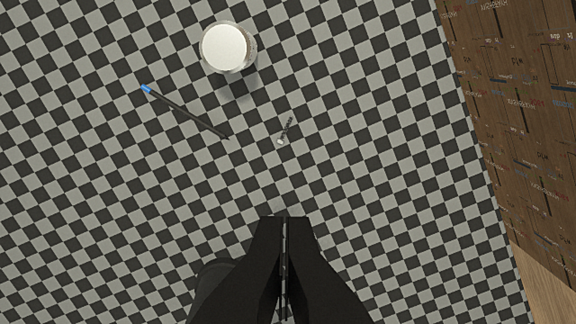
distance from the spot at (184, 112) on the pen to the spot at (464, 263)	487 millimetres
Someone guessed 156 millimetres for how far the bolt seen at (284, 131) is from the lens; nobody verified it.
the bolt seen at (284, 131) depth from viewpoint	548 millimetres
